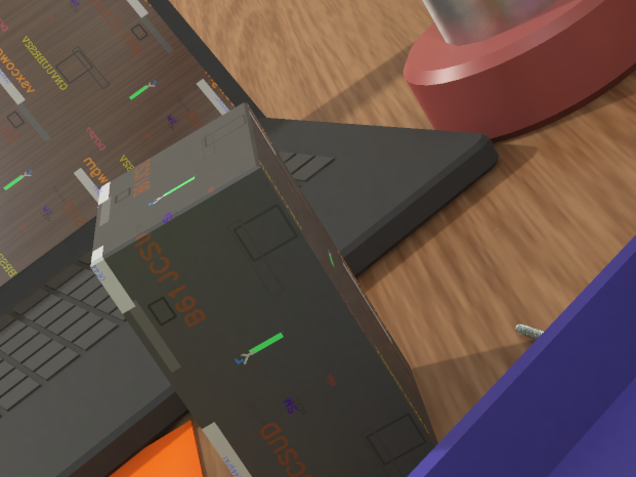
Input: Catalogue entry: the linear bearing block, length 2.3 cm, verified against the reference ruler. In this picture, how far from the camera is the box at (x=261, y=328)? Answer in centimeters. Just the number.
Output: 40
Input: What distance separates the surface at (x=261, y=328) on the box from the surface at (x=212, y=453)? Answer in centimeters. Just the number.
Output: 11.3
